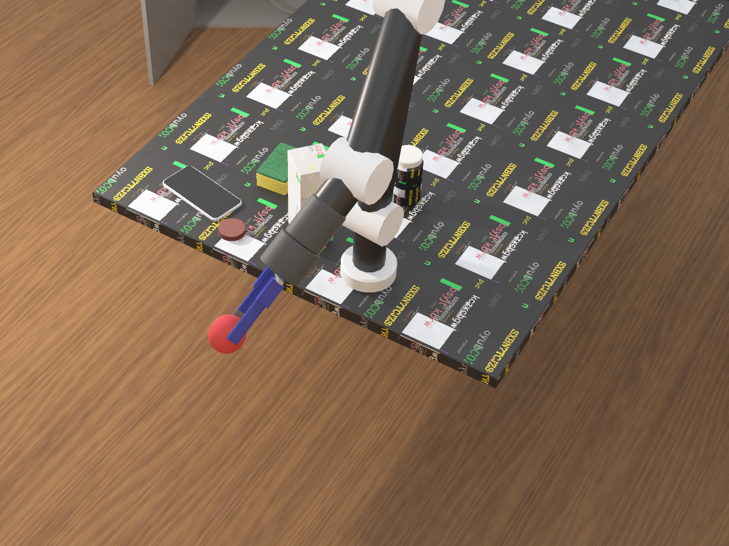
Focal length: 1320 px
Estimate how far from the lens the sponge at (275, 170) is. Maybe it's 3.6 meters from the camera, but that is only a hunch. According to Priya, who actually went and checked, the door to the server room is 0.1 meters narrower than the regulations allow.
The depth is 2.64 meters.
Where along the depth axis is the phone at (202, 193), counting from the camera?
2.63 meters or so.
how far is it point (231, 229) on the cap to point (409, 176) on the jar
Approximately 0.36 meters.
